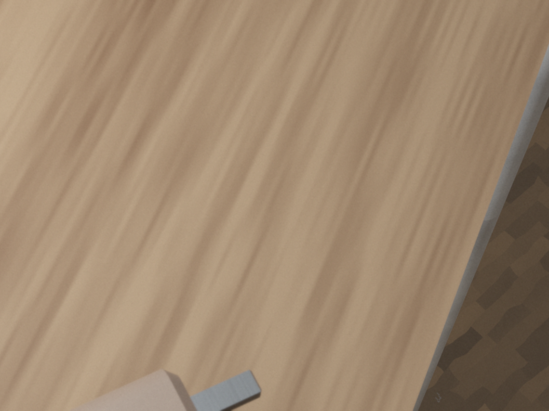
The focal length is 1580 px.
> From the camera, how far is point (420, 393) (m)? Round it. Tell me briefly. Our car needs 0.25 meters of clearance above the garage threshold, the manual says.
0.96 meters or so.
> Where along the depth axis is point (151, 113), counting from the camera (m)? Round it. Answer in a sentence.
The camera is 0.43 meters from point (151, 113).
